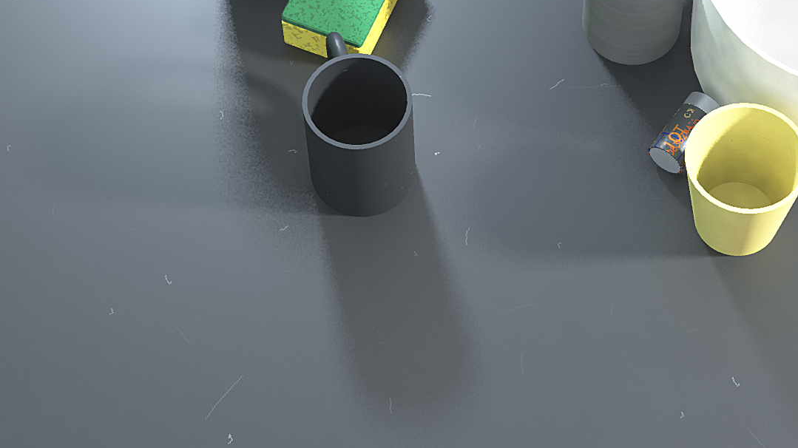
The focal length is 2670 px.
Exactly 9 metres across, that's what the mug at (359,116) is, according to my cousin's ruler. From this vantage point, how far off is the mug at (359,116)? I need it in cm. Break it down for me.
9 metres can't be right, so I'll go by the picture.
Real size ≈ 6.6 cm
Opposite edges: (305, 126), (412, 121)
Size in the image = √((412 - 305)² + (126 - 121)²) = 107 px
Depth = focal length × real size / size in the image = 2670 × 6.6 / 107 = 164.7 cm
